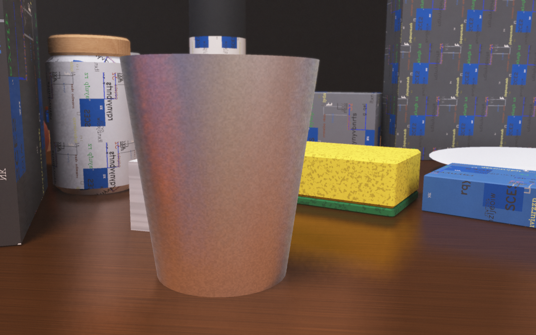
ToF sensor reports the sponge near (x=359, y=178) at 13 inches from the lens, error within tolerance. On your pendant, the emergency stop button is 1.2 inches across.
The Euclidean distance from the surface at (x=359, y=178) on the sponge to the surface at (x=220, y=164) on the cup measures 7 inches.
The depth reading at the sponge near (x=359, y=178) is 13 inches.
